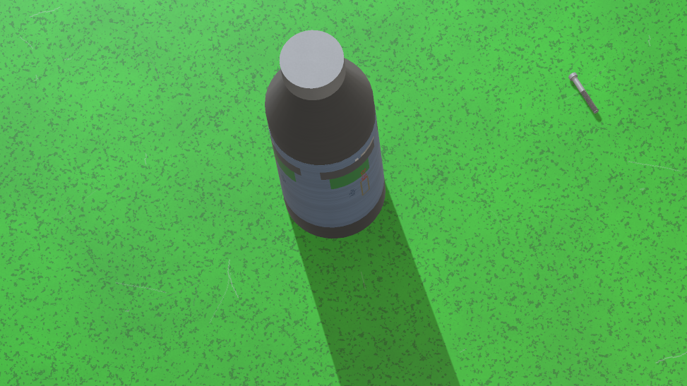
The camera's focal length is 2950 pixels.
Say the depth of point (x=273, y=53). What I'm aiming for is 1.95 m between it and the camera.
1.54 m
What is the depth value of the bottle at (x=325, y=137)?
1.39 m
